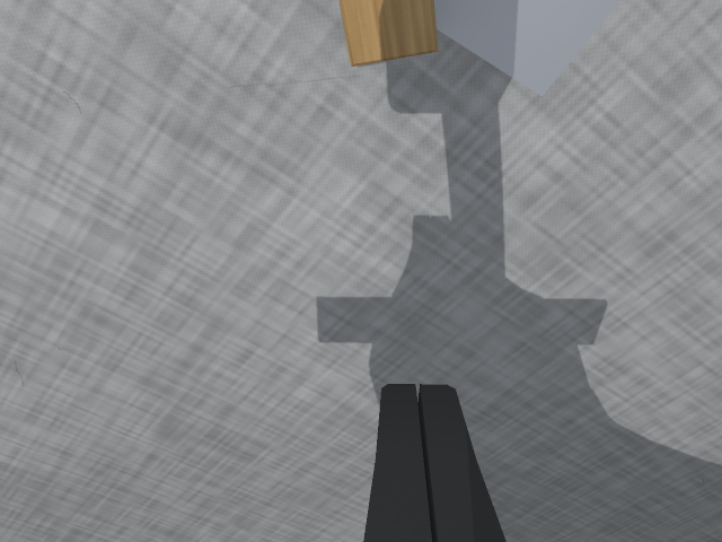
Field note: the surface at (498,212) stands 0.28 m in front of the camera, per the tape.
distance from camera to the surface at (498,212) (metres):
0.28
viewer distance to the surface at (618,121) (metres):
0.253
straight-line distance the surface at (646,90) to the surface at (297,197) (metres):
0.15
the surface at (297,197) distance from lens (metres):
0.273
